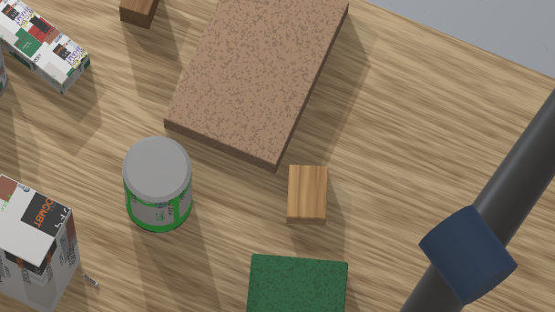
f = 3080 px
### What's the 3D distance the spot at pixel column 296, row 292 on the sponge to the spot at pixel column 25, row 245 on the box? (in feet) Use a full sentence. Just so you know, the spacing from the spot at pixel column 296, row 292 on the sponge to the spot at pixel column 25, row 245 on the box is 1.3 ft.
A straight line from the spot at pixel column 296, row 292 on the sponge to the spot at pixel column 25, row 245 on the box would be 1.3 ft long.

